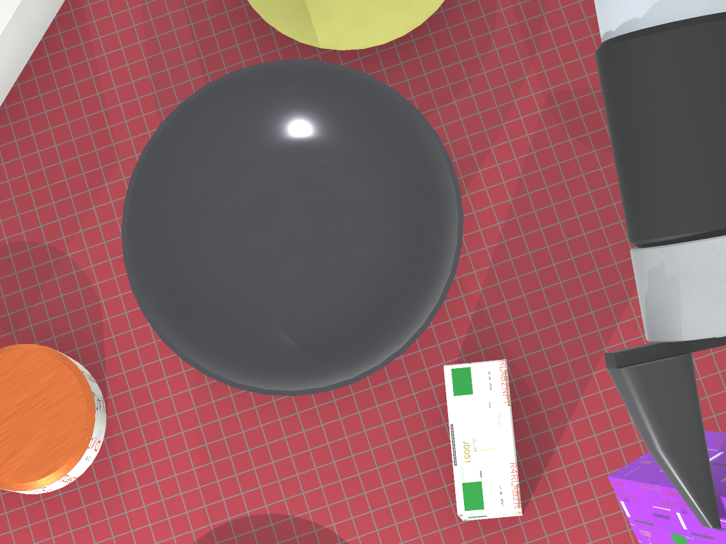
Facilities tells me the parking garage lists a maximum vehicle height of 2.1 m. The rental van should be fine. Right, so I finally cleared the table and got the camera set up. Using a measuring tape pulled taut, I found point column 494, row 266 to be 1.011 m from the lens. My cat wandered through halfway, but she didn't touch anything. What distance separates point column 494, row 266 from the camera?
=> 1.011 m
